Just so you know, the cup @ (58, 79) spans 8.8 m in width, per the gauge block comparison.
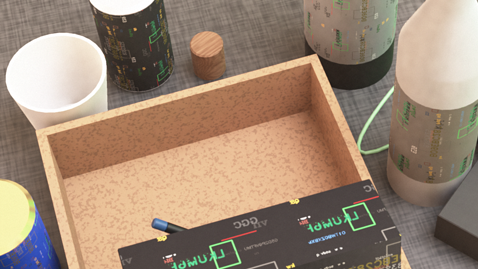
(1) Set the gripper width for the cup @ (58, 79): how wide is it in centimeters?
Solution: It looks closer to 8.8 cm, so I'd double-check that 8.8 m.
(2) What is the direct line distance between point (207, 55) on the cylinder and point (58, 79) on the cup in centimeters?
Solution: about 14.3 cm
